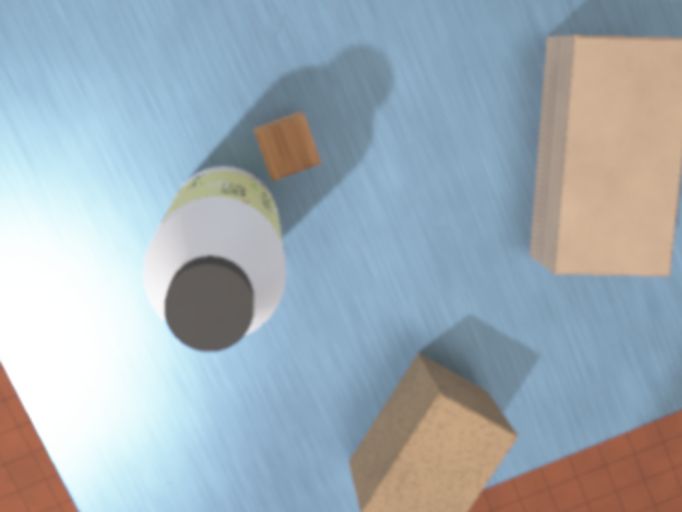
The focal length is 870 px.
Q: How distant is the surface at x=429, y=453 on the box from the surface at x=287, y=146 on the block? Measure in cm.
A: 15.5
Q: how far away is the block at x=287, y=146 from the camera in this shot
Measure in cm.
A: 40.1
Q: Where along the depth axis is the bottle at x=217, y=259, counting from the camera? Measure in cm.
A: 28.9
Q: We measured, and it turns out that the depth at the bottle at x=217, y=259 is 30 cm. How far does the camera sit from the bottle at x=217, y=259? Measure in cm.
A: 30
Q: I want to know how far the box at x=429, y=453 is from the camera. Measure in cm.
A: 42.7
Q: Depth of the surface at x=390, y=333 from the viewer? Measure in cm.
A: 47.1
